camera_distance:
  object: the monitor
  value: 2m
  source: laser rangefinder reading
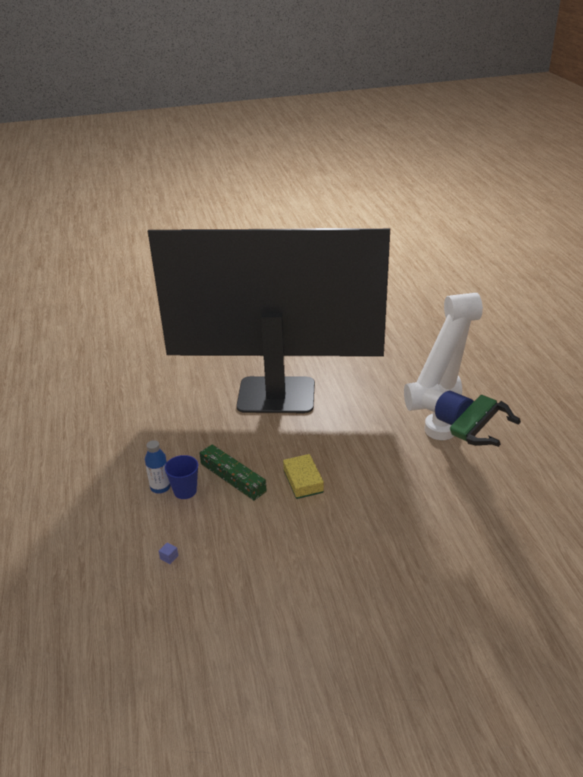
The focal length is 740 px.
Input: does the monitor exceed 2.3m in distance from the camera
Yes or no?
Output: No.
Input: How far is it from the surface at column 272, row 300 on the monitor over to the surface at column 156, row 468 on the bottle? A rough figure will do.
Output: Straight line: 0.5m.
